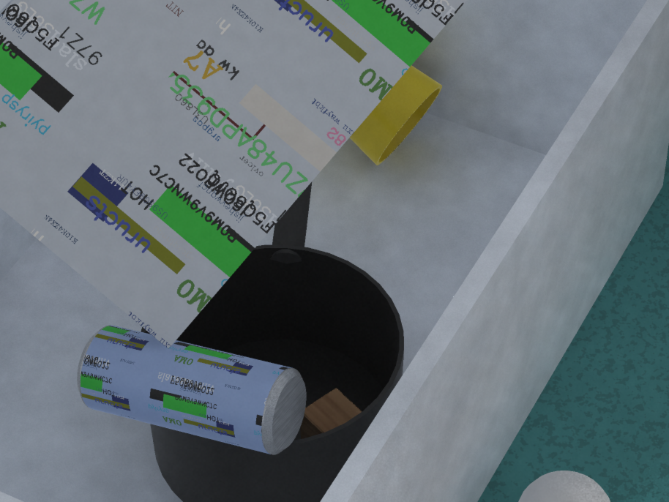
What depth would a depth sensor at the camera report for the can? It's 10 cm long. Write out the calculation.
Physical span ~ 10.0 cm (from the question)
Edge pixels: (80, 360), (303, 416)
Span in the image = sqrt((303 - 80)**2 + (416 - 360)**2) = 230 px
Focal length ~ 2120 px
Distance from the camera = focal length * physical span / span in the image = 2120 * 10.0 / 230 = 92.2 cm
